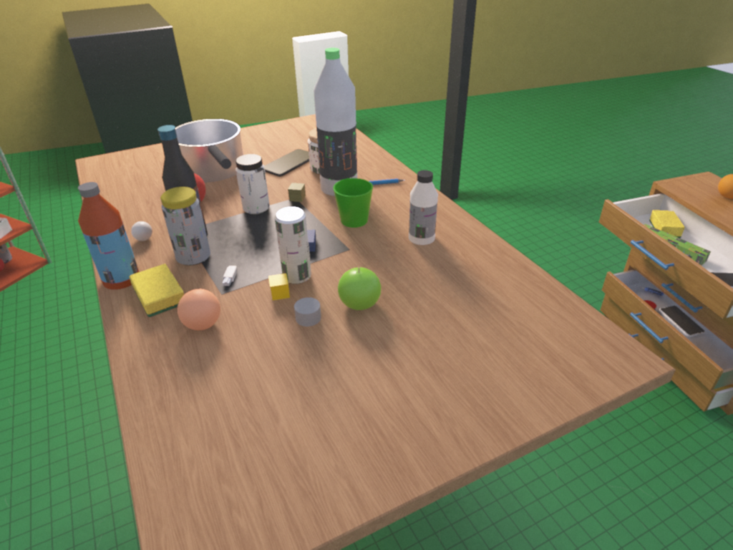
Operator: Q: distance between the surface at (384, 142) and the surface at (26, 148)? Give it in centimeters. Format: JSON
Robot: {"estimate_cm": 224.9}
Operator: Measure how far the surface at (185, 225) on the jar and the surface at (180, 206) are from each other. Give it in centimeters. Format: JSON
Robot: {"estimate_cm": 3.9}
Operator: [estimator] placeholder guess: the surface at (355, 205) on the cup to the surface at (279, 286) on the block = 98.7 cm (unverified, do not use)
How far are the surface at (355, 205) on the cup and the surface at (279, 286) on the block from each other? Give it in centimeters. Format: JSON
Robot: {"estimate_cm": 26.2}
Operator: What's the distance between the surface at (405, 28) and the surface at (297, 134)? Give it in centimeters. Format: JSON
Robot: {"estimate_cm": 251.4}
